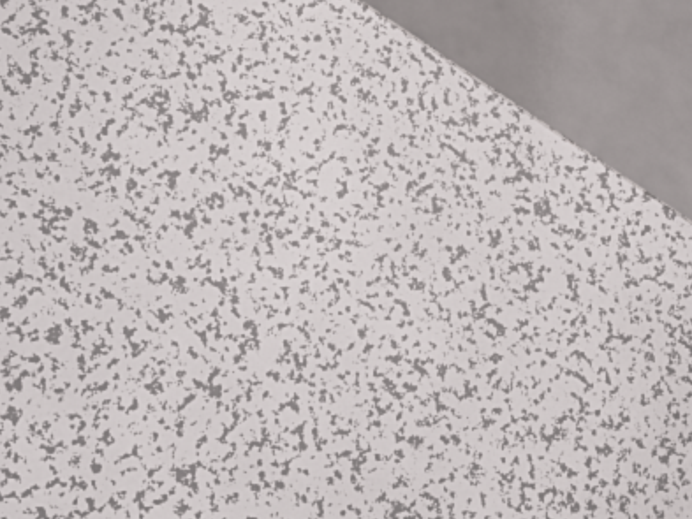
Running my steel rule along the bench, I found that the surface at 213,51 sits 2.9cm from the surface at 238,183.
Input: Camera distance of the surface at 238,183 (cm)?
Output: 24.4cm.
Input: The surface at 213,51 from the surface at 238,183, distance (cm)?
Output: 2.9cm.
